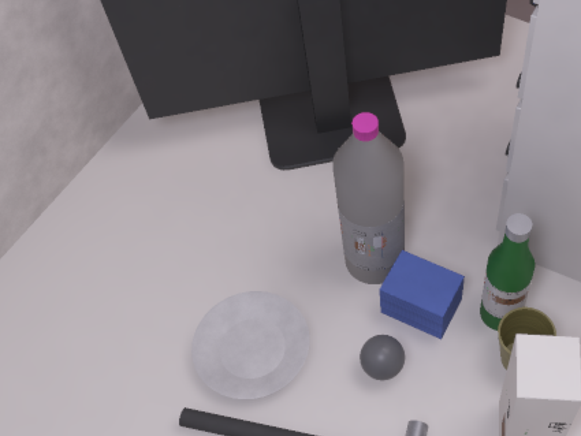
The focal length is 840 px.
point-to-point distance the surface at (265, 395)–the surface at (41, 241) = 17.4 in
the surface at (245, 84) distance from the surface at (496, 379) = 22.3 in
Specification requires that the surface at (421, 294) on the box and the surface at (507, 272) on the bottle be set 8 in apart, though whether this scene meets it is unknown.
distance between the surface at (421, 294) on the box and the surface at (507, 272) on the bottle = 5.3 in
